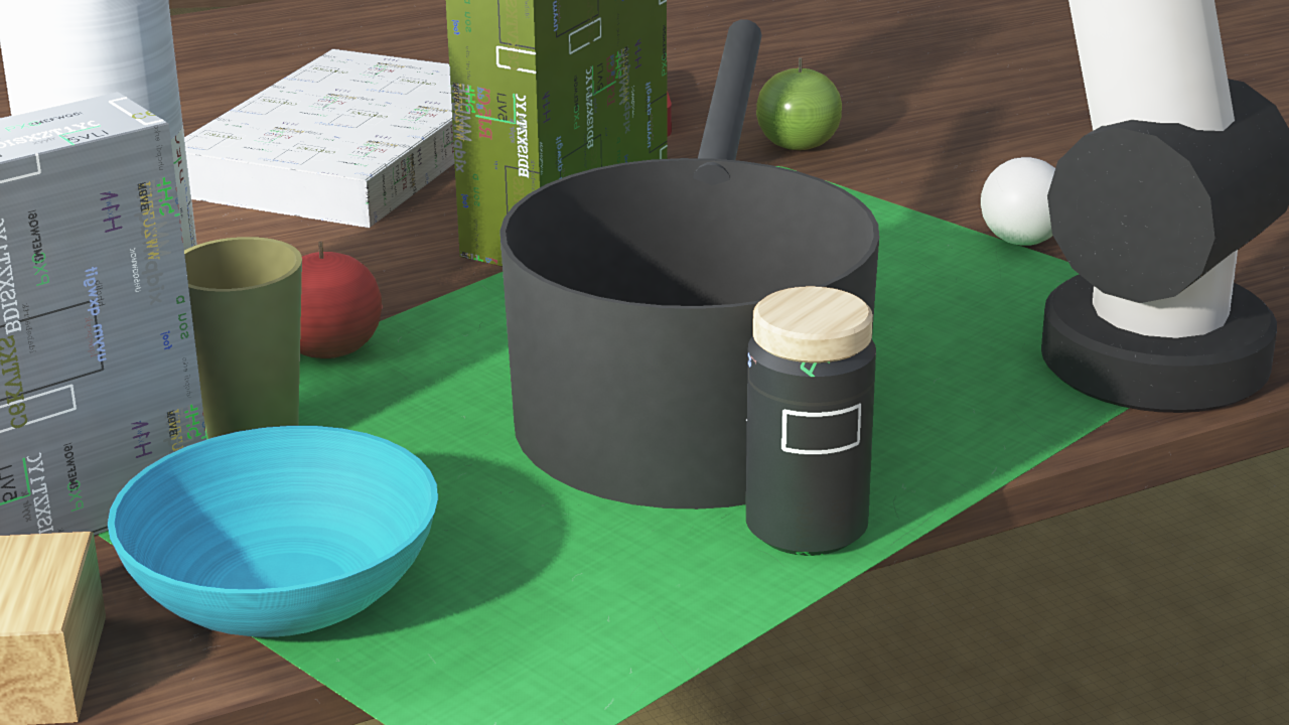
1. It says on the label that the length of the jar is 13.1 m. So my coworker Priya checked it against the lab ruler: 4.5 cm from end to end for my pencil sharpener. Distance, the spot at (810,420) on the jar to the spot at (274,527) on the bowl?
27.3 cm
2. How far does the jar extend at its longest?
13.1 m can't be right. It looks like about 13.1 cm.
